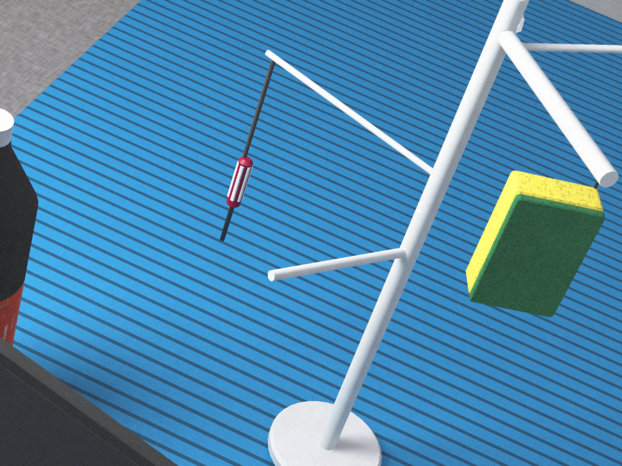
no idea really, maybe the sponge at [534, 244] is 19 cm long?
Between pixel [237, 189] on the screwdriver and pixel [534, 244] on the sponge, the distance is 39.4 cm.
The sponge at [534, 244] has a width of 6.5 cm.
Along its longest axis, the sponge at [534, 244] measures 9.6 cm.
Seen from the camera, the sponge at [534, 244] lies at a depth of 85 cm.
